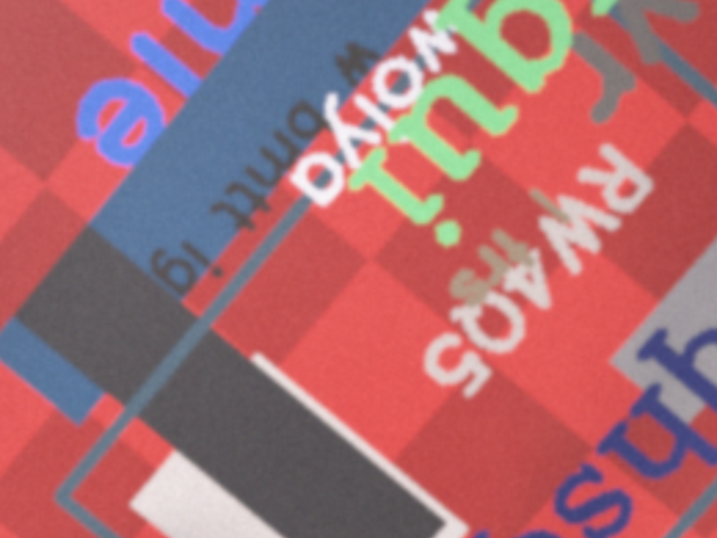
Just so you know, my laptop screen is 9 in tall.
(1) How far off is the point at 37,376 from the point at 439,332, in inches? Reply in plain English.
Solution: The distance is about 2 in.
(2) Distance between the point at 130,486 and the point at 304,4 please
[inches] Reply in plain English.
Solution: Estimated: 3 in.
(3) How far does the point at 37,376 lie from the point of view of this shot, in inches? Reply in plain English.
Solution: The camera is 5 in from the point at 37,376.
